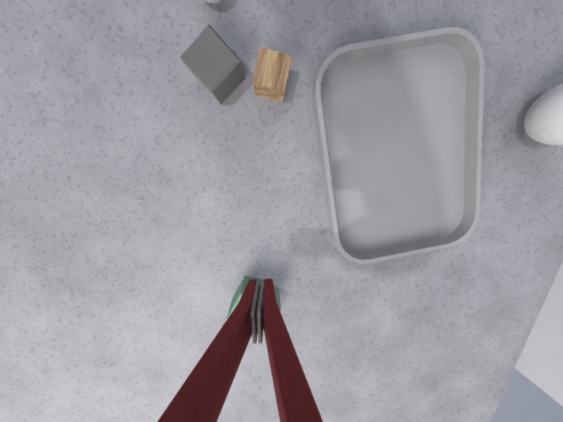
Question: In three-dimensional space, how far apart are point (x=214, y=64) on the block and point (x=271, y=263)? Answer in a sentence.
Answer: That's roughly 0.181 m.

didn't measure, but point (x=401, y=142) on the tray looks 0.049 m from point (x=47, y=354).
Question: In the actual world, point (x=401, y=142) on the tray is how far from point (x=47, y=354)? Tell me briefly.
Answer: Looks like 0.44 m.

